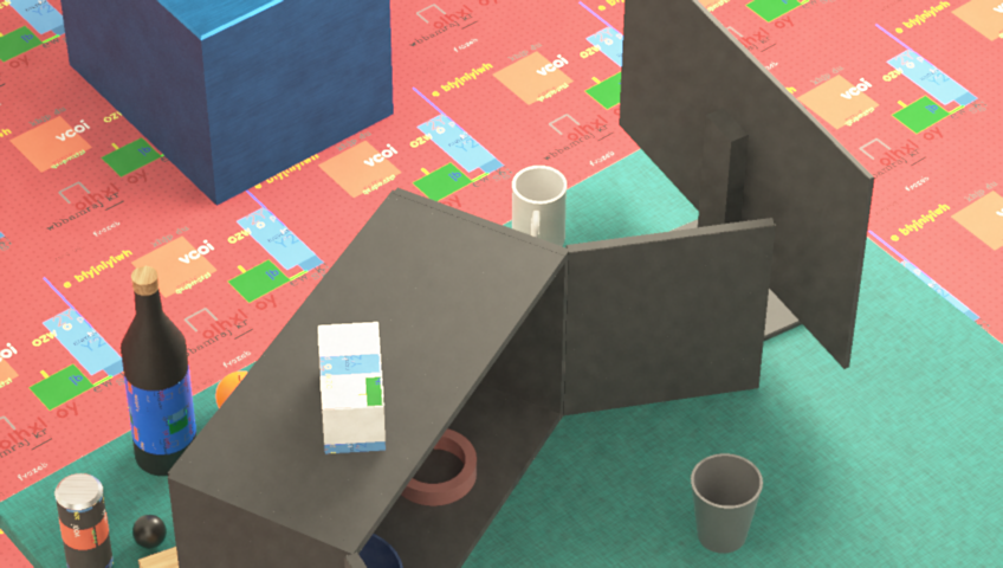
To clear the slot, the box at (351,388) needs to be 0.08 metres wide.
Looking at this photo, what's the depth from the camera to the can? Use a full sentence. Relative to the camera, the can sits at a depth of 3.15 metres.
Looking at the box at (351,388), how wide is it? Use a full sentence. The width across the box at (351,388) works out to 0.06 metres.
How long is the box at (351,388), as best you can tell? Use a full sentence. Along its longest axis, the box at (351,388) measures 0.14 metres.
